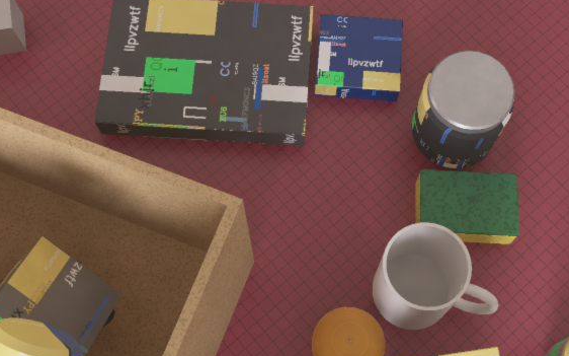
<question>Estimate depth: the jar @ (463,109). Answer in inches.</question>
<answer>33.1</answer>
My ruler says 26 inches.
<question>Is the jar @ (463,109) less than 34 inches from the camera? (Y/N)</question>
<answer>Y.</answer>
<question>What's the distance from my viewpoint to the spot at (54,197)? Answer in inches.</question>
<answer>28.9</answer>
